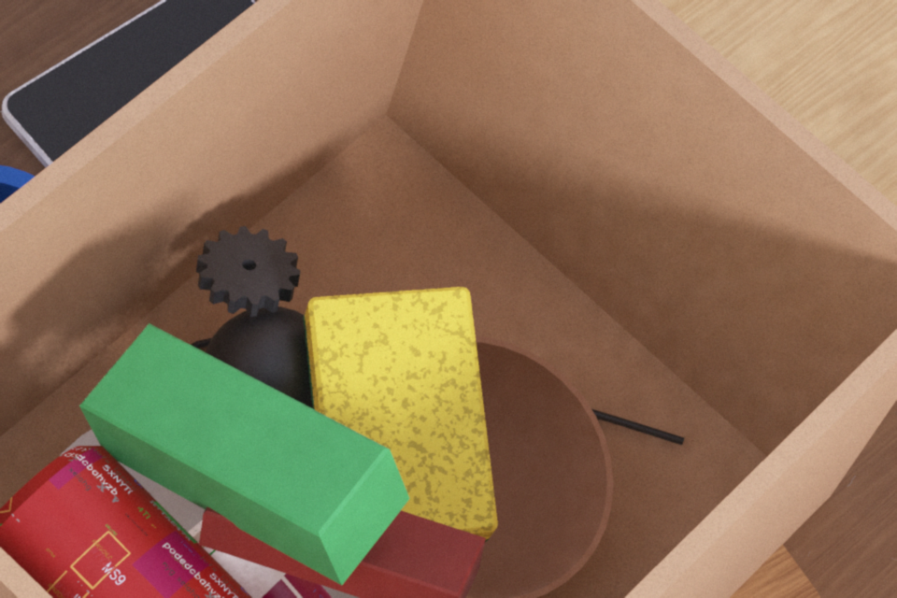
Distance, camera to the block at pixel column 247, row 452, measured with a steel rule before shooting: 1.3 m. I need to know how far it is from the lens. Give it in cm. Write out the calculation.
Distance from the camera ≈ 130.0 cm (from the question)
No estimate is needed, so the answer is 130.0 cm.
